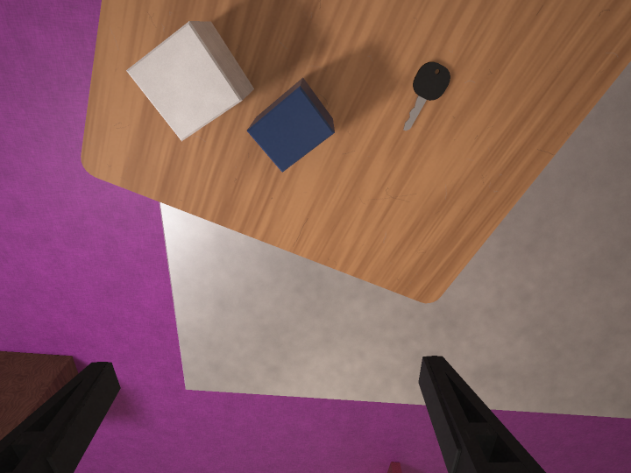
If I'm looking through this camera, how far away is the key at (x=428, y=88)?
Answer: Roughly 301 mm from the viewpoint.
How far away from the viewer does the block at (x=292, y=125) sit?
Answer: Its depth is about 270 mm.
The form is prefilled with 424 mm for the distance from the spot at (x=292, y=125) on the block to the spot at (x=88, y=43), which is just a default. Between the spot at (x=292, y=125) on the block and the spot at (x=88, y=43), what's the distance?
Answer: Approximately 903 mm.
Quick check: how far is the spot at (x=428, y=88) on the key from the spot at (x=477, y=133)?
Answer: They're about 63 mm apart.
